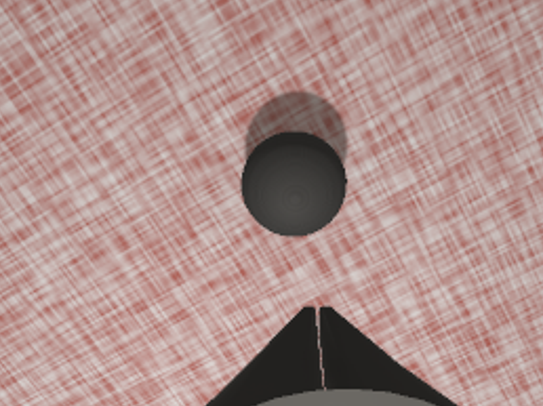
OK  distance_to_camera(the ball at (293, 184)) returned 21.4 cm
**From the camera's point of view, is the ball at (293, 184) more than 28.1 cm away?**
Nope

